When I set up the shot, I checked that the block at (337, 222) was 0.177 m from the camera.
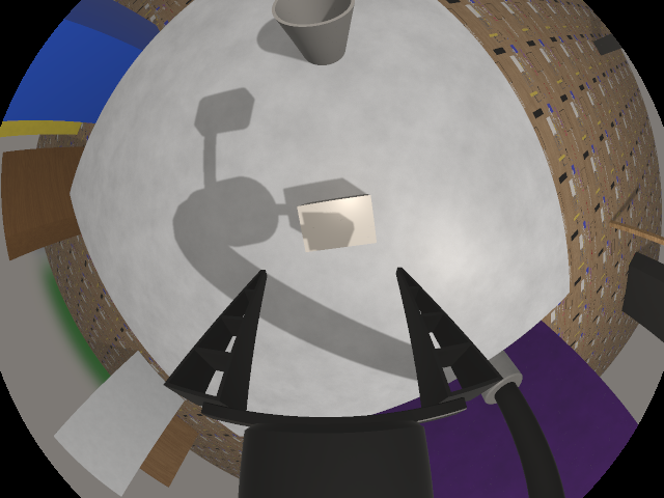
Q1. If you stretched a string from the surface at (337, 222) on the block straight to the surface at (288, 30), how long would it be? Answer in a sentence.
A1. As the crow flies, the surface at (337, 222) on the block to the surface at (288, 30) is 0.171 m.

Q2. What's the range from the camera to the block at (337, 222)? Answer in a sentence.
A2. The camera sees the block at (337, 222) at a depth of 0.177 m.

